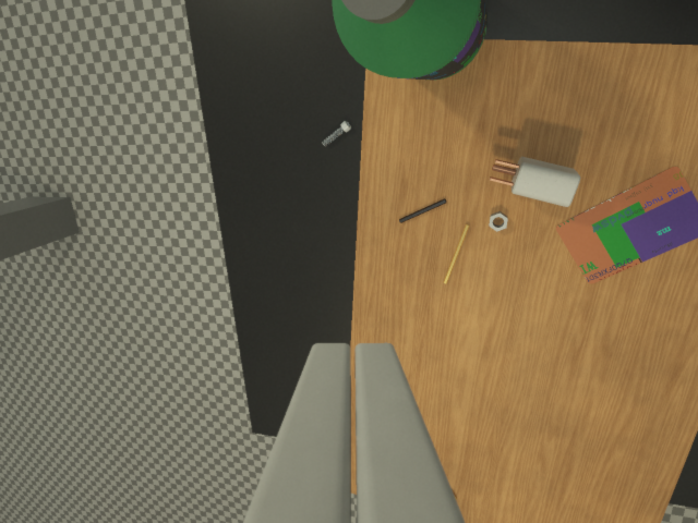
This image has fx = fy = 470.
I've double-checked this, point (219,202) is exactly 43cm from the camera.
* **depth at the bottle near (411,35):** 20.1cm
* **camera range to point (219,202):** 43cm
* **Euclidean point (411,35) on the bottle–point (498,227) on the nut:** 19.3cm
